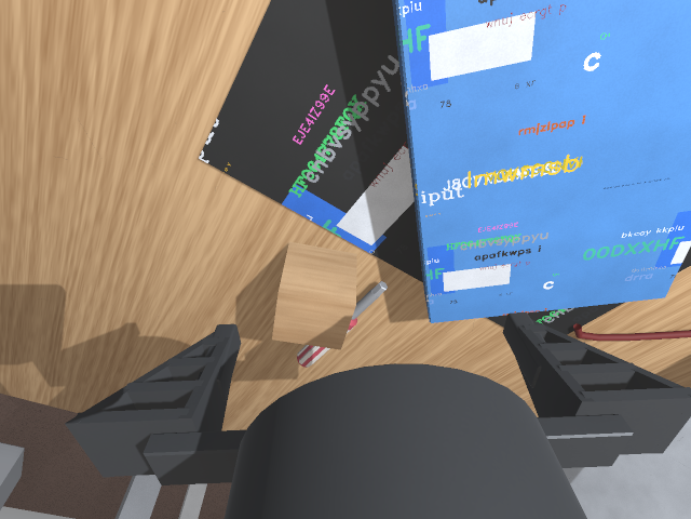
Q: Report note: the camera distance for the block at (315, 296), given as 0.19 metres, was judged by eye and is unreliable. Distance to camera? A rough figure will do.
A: ~0.24 metres
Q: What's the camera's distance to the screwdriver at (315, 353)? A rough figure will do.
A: ~0.33 metres
